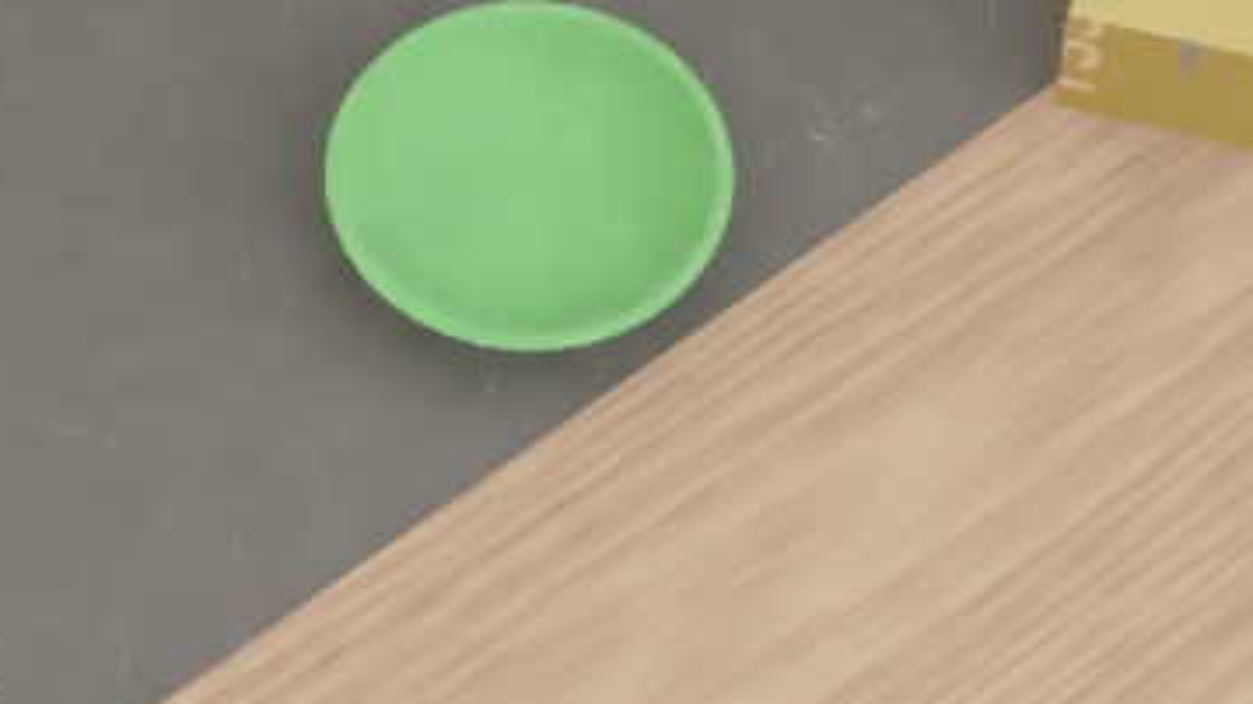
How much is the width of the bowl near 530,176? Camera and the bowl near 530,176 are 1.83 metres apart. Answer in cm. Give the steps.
Distance from the camera = 183.0 cm (from the question)
Edges: (327, 175), (729, 175)
Apparent span = 729 - 327 = 402 px
Focal length ≈ 8250 px
True span = distance from the camera * apparent span / focal length = 183.0 * 402 / 8250 = 8.9 cm
